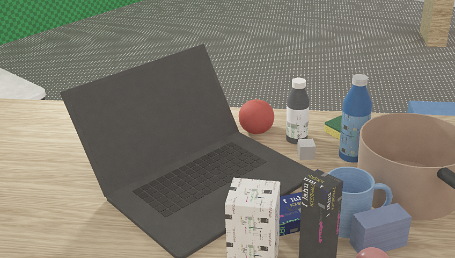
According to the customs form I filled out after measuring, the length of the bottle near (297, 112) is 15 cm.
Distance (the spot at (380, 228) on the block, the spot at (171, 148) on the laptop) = 47 cm
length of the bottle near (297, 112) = 15 cm
